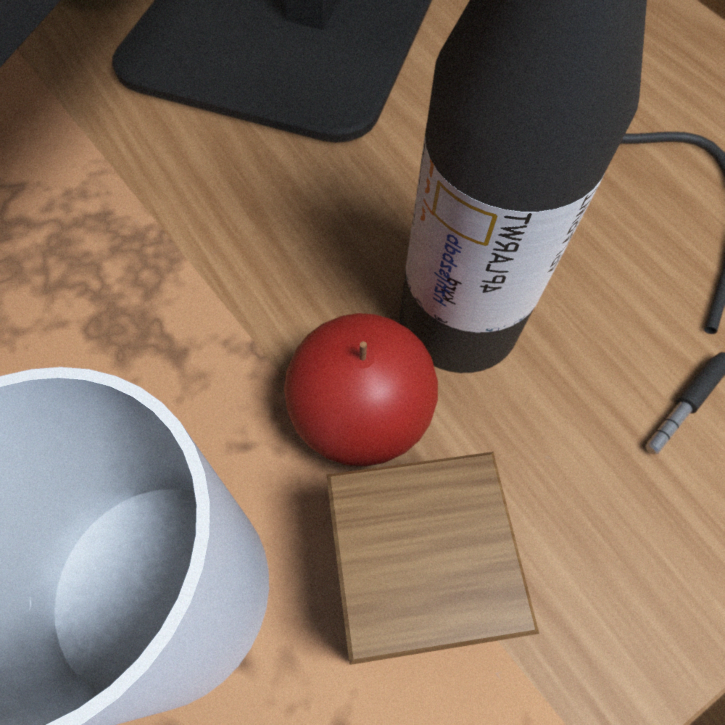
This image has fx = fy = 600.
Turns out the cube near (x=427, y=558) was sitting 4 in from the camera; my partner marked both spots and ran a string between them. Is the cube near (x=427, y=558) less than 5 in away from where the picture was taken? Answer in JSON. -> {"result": true}
